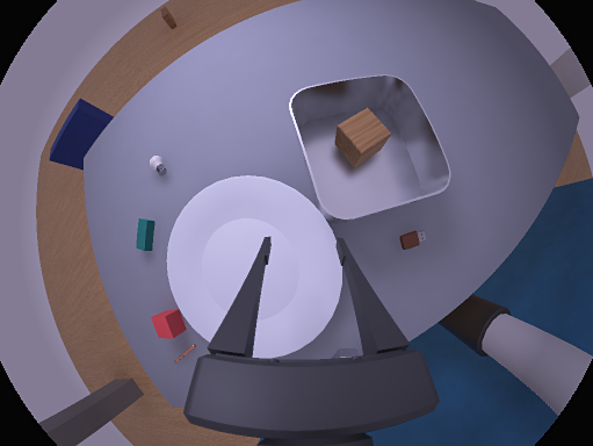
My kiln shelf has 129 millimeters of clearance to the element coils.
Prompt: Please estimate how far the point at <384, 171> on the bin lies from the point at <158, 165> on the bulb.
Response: About 325 millimeters.

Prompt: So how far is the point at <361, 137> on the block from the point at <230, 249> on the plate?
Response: About 202 millimeters.

